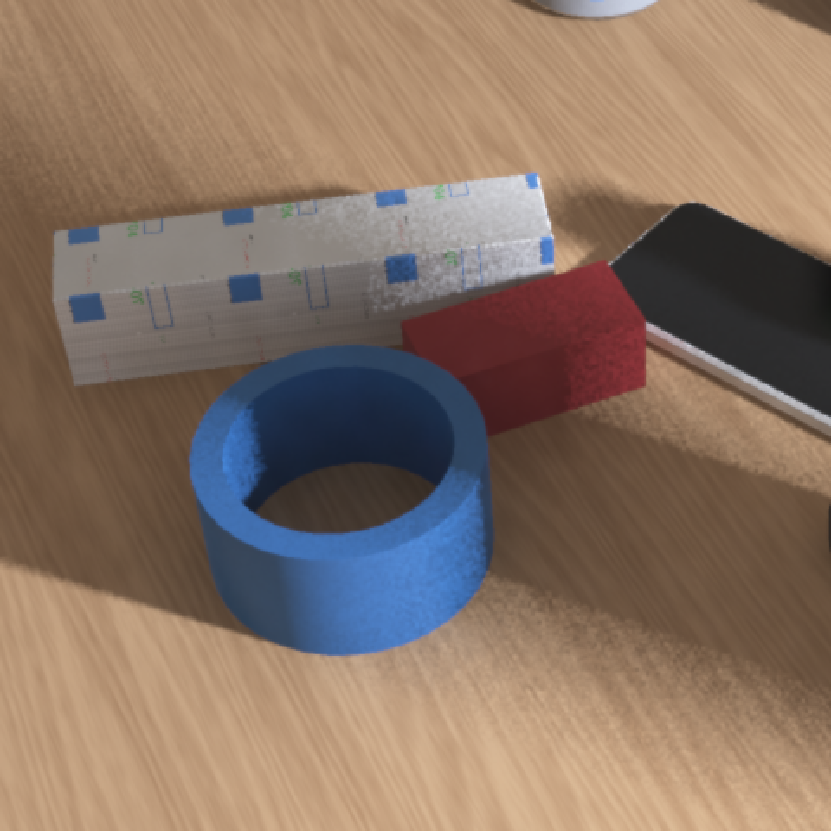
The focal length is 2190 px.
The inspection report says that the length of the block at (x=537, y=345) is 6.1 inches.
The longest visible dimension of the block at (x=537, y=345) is 6.1 inches.
